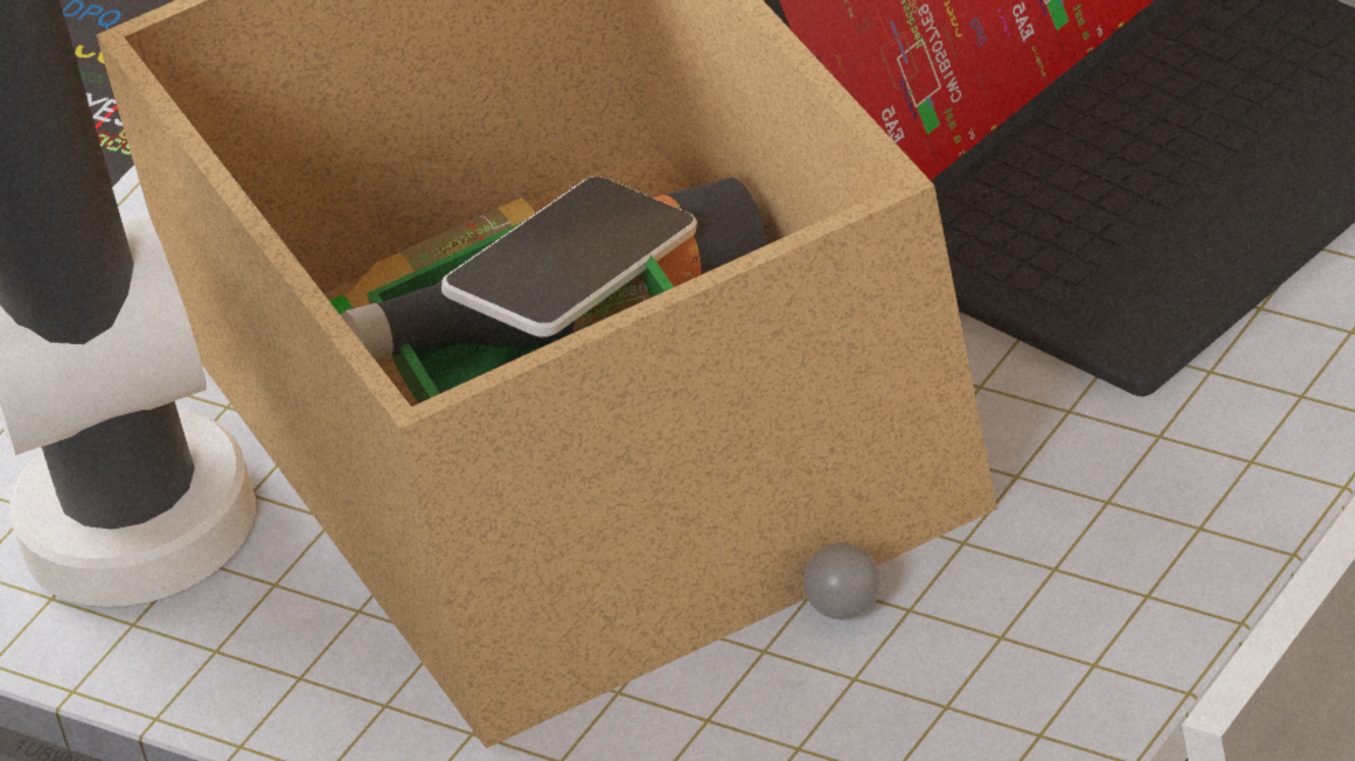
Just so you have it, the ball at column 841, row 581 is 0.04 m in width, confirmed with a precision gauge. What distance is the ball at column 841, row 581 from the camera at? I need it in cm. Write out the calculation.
Real size = 4.0 cm (from the question)
Edge pixels: (815, 554), (869, 608)
Apparent size = sqrt((869 - 815)^2 + (608 - 554)^2) = 76 px
Focal length: about 6790 px
Depth = focal length * real size / apparent size = 6790 * 4.0 / 76 = 357.4 cm
